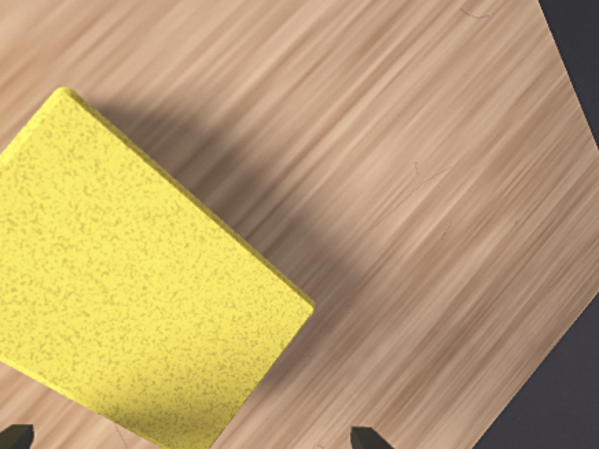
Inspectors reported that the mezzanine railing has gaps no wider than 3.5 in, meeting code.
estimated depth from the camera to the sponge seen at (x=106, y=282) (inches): 4.7
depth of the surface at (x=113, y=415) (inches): 4.9
